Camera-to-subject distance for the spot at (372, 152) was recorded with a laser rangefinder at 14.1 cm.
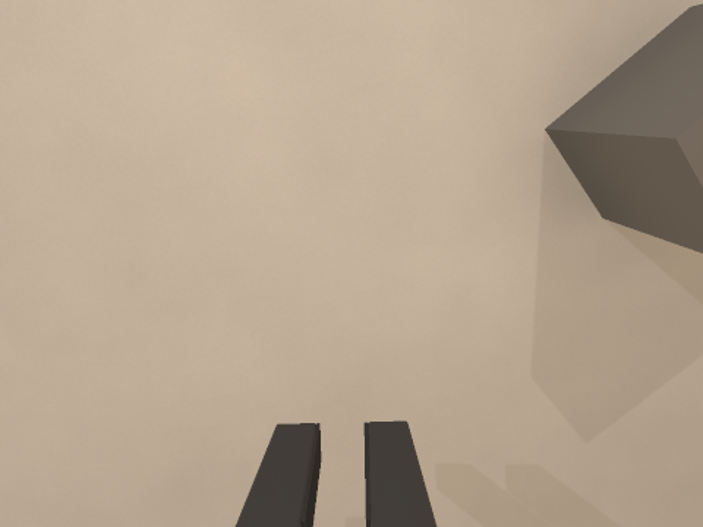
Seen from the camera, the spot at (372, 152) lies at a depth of 14.1 cm.
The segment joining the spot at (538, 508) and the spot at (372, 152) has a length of 15.2 cm.
